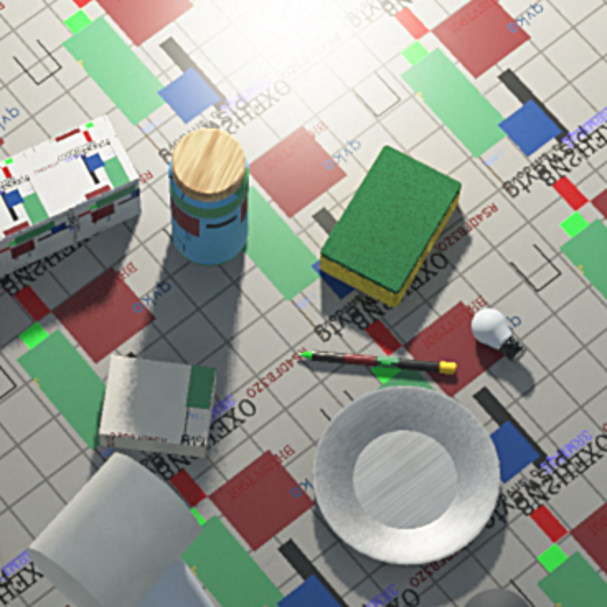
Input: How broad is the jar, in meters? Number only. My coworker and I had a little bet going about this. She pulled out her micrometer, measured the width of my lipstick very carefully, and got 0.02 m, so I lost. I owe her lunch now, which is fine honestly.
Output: 0.06
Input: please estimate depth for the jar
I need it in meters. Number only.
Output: 2.03
